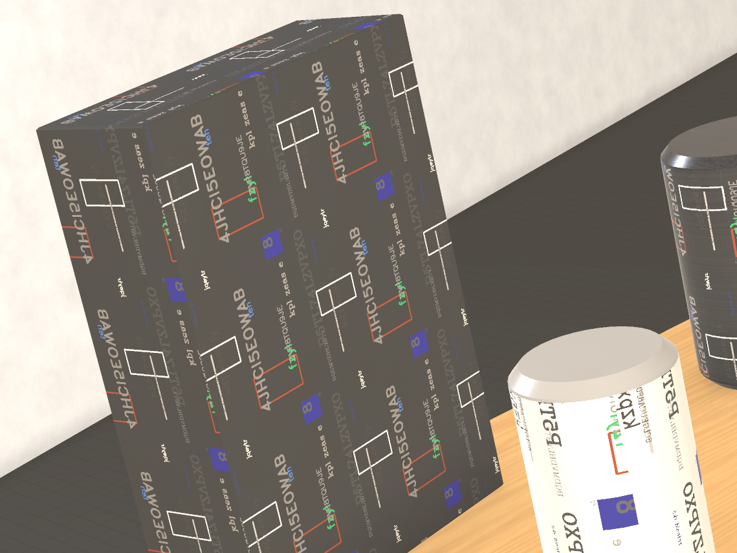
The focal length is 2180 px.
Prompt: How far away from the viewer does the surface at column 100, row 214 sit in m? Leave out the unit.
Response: 0.803

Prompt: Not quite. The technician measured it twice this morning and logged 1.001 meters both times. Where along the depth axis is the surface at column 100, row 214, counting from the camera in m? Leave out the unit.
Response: 1.001

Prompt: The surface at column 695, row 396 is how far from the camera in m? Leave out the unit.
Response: 1.223

